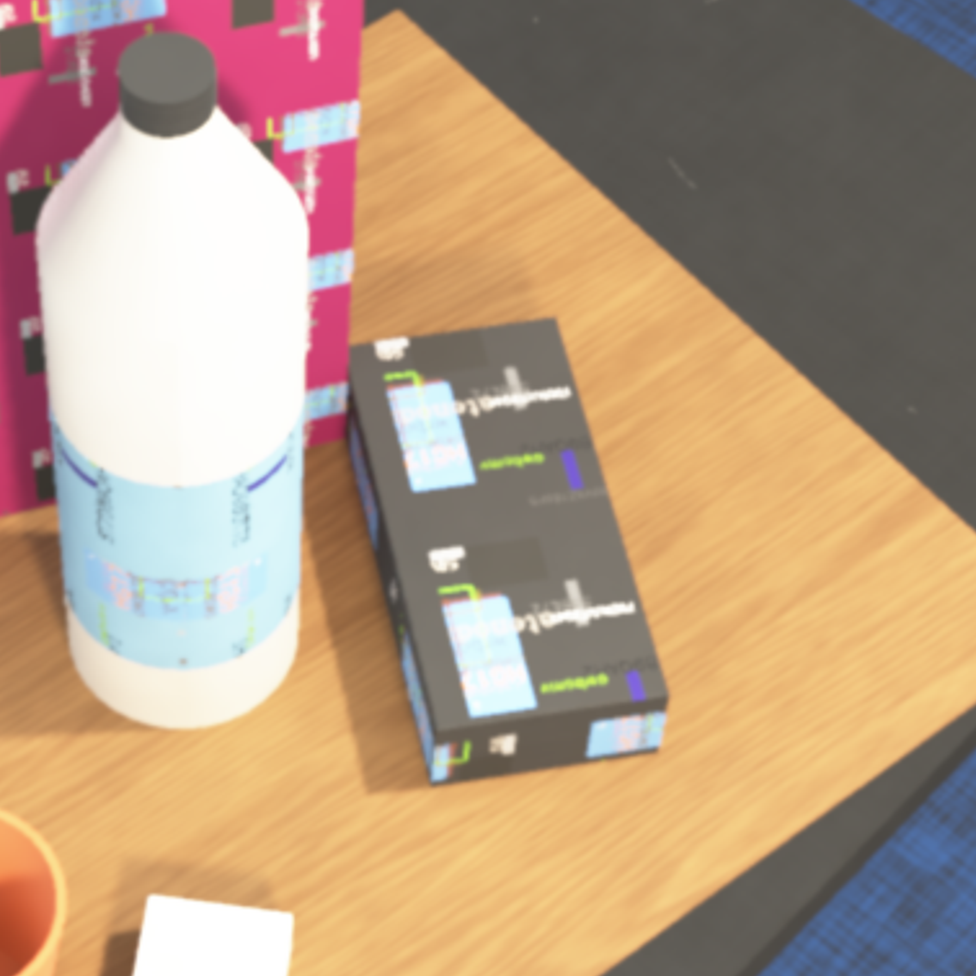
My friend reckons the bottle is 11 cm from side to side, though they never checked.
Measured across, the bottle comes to 8 cm.
